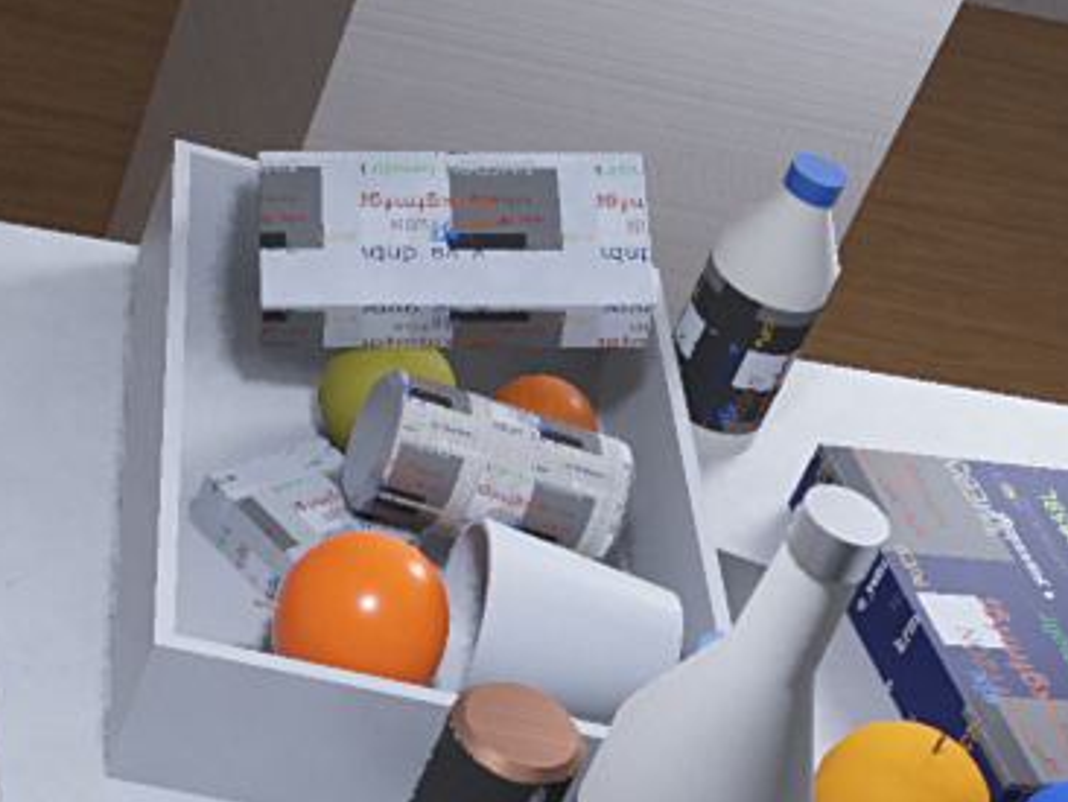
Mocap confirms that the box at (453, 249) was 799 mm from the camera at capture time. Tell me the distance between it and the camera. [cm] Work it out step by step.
Distance ≈ 79.9 cm (given)
No estimate is needed, so the answer is 79.9 cm.
